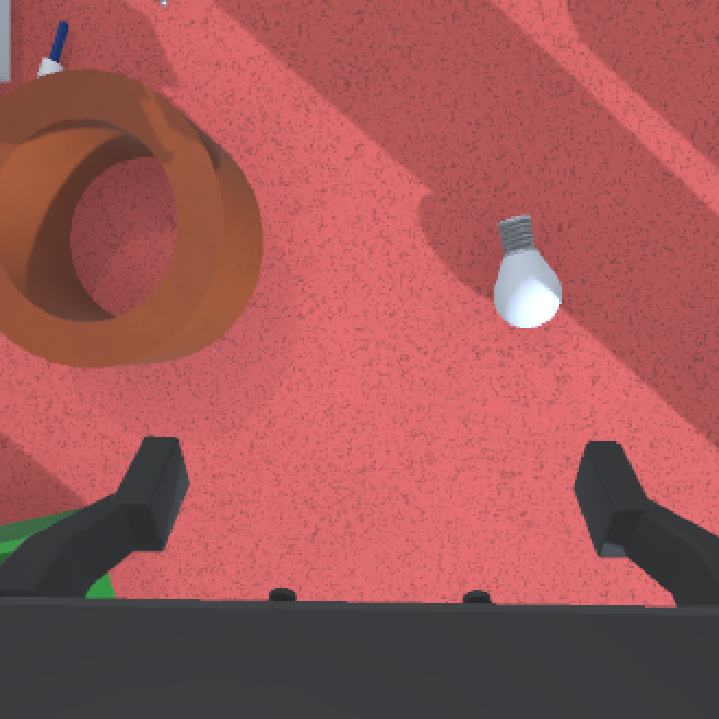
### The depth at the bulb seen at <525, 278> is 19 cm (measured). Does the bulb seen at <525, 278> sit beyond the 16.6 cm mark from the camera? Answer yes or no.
Yes.

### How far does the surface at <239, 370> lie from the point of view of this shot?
22.8 cm.

